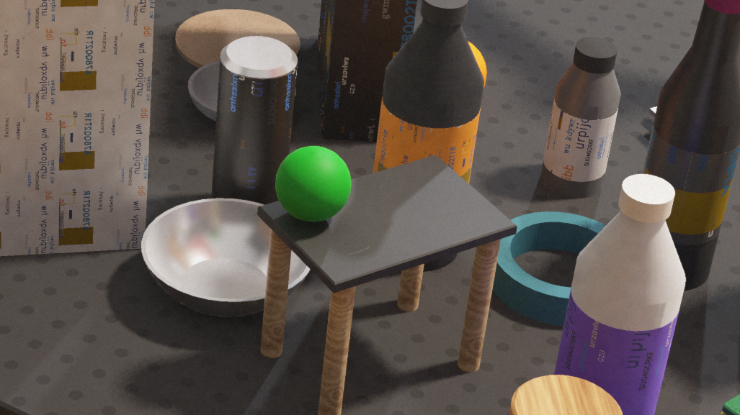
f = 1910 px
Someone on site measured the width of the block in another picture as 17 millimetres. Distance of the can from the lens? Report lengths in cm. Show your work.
Actual span ≈ 5.2 cm
Edge pixels: (216, 116), (291, 123)
Span in the image = sqrt((291 - 216)^2 + (123 - 116)^2) = 75 px
Depth = focal length * actual span / span in the image = 1910 * 5.2 / 75 = 132.4 cm
